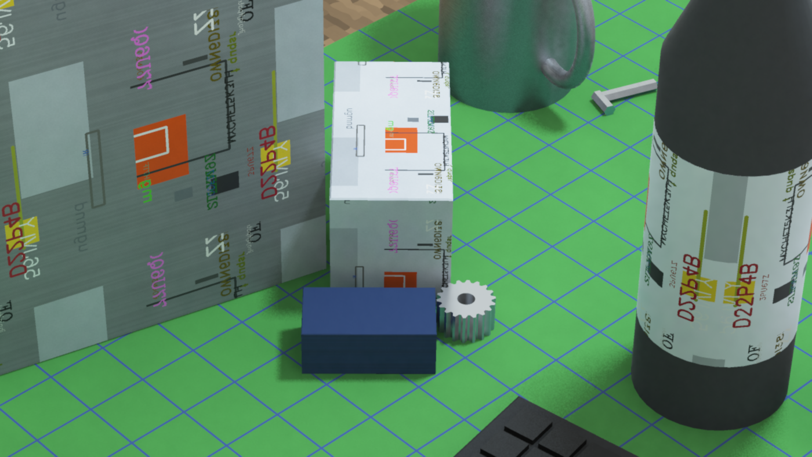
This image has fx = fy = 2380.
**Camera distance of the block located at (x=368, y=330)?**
Close to 1134 millimeters.

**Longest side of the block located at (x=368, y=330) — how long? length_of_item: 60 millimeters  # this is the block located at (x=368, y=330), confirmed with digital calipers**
That's given as 60 millimeters.

